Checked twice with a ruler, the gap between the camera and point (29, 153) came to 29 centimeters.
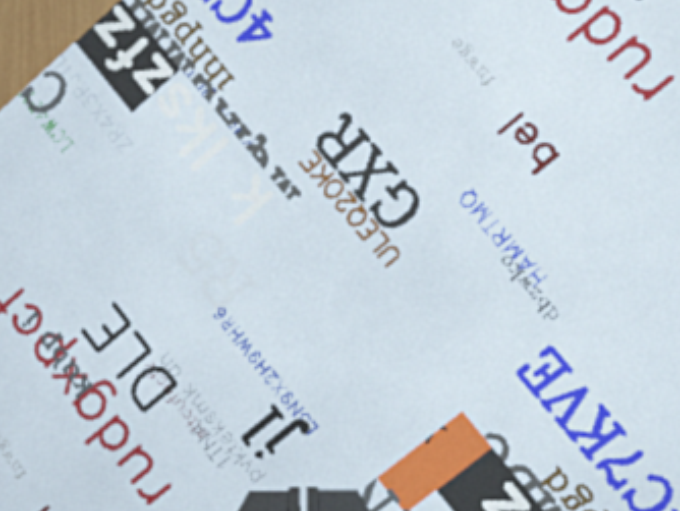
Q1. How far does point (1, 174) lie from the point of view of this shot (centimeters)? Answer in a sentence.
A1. Point (1, 174) is at a depth of 29.1 centimeters.

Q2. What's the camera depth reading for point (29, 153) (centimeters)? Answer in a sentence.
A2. The camera is separated from point (29, 153) by 29 centimeters.

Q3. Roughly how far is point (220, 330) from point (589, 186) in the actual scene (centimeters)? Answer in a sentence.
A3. Point (220, 330) and point (589, 186) are 13.6 centimeters apart.

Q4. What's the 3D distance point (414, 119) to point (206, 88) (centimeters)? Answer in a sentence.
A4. From point (414, 119) to point (206, 88) it is 7.6 centimeters.

